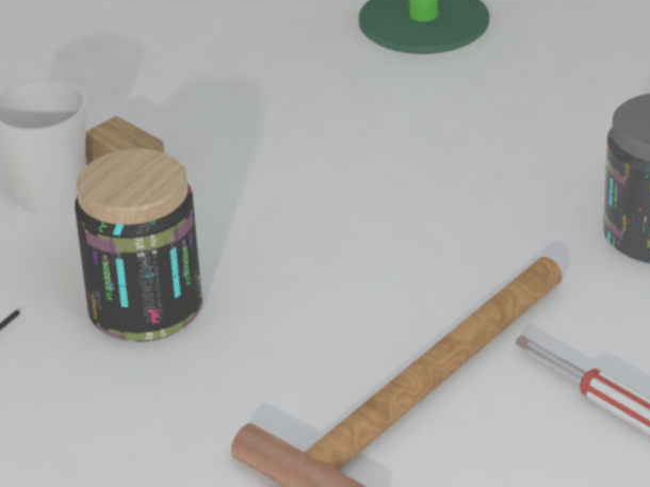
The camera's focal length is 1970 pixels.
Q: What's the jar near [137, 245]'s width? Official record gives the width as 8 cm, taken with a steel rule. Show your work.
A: Actual span = 8.0 cm, as given
There's nothing to calculate: the width is 8.0 cm.
